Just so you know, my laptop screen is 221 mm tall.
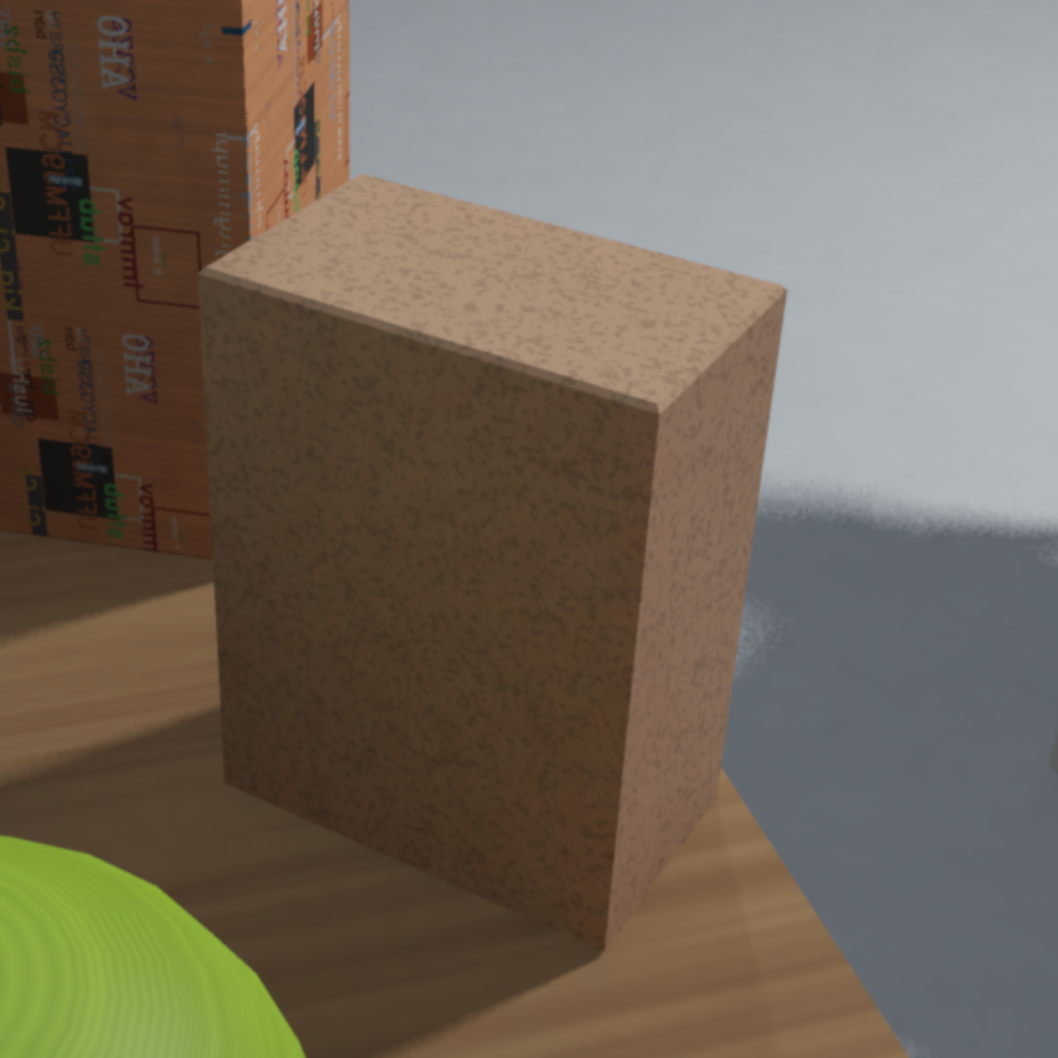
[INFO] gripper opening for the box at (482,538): 75 mm
